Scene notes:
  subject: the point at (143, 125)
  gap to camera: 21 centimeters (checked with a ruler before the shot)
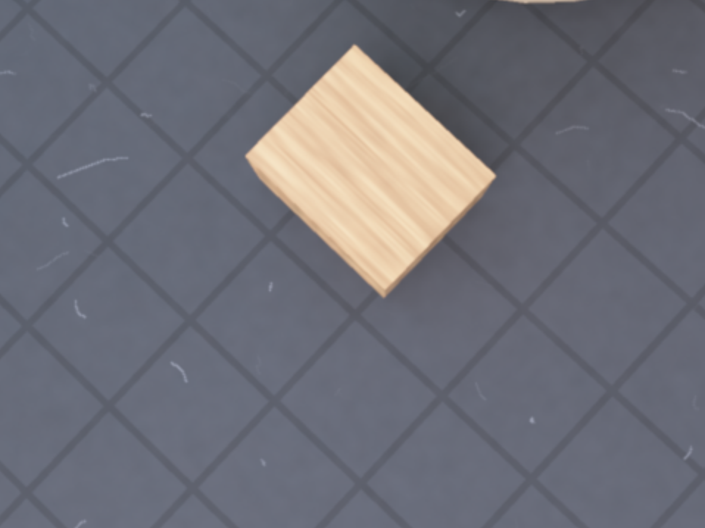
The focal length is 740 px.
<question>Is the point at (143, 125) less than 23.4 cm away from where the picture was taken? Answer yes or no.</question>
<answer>yes</answer>
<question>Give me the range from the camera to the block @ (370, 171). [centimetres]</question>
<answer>~18.2 cm</answer>
